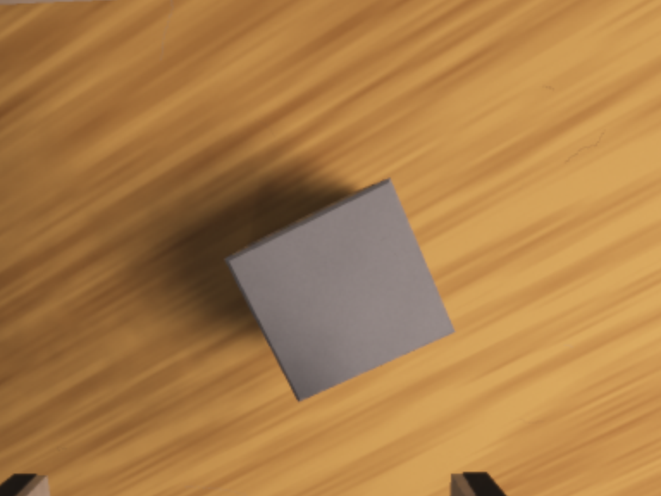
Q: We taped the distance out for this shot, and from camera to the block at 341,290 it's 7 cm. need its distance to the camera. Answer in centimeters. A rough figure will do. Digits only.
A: 7
